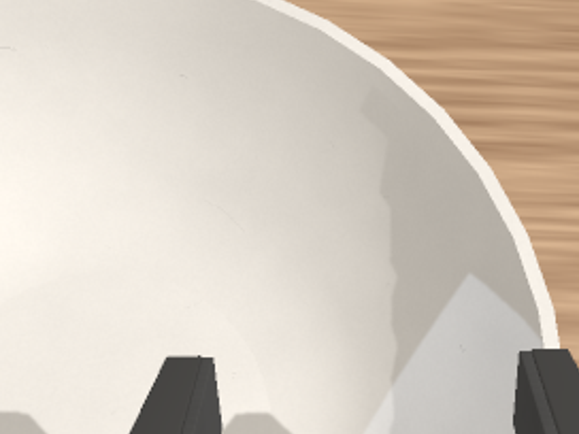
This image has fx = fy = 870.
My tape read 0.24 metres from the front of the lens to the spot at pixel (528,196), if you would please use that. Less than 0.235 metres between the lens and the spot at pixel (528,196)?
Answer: nope
